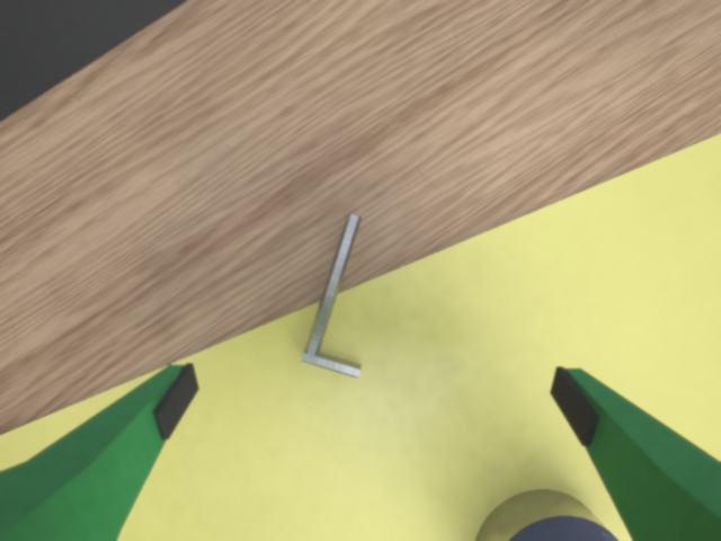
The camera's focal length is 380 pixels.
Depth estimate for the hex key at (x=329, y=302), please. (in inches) 5
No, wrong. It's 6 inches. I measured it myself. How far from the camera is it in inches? 6
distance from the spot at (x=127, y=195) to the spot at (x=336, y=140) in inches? 3
